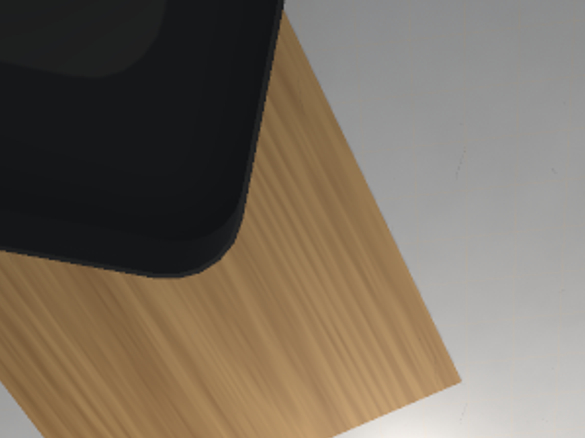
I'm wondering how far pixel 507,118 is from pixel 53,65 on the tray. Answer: About 22.6 cm.
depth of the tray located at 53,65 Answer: About 29.9 cm.
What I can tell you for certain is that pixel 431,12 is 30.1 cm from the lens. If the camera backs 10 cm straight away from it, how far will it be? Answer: 40.1 cm.
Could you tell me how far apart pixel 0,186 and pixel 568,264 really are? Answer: About 30.6 cm.
